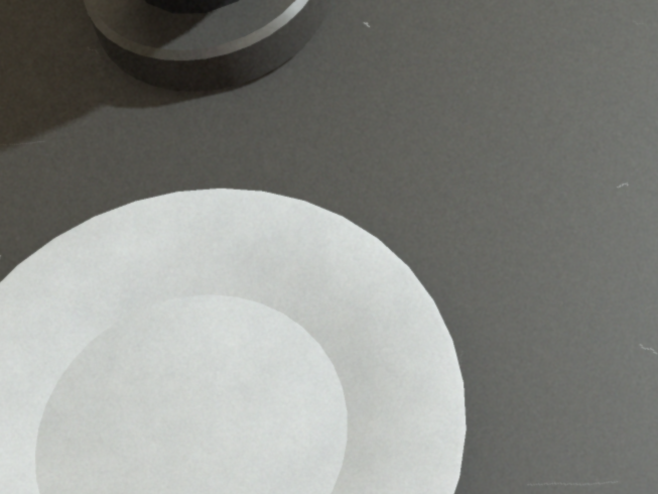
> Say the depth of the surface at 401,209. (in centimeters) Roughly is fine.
71 cm.
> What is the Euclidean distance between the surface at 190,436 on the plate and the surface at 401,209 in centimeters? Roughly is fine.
roughly 16 cm
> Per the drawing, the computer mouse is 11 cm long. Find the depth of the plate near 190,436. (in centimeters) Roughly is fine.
65 cm.
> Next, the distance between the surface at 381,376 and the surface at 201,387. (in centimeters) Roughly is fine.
They're about 9 cm apart.
